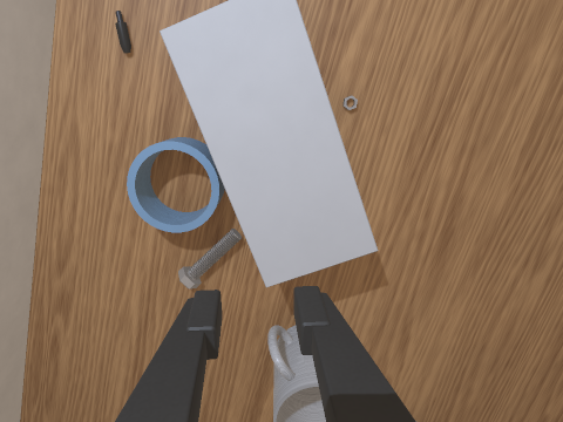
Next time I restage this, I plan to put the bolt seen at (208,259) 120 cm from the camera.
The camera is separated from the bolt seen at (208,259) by 42.3 cm.
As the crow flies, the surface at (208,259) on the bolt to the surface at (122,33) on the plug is 24.6 cm.
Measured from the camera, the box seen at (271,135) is 31.2 cm away.
